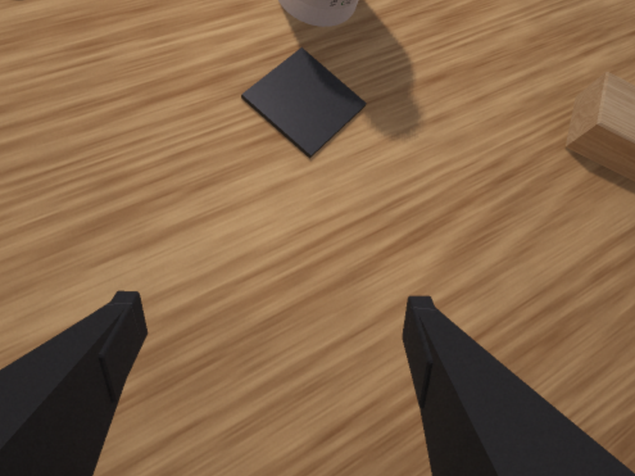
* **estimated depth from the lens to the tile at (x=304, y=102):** 29.8 cm
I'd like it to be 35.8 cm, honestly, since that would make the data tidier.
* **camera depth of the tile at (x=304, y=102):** 29.8 cm
